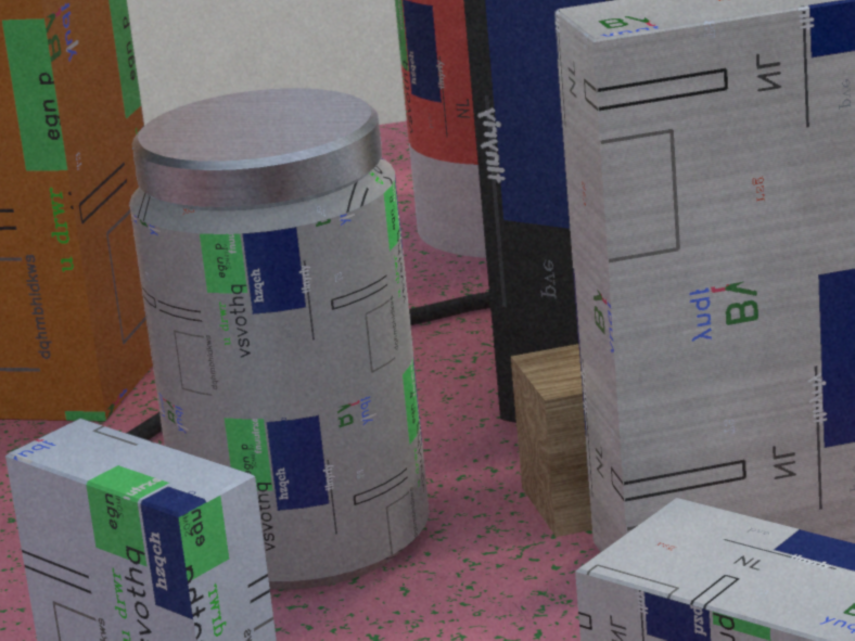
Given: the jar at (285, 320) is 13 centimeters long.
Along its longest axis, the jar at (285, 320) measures 13 centimeters.
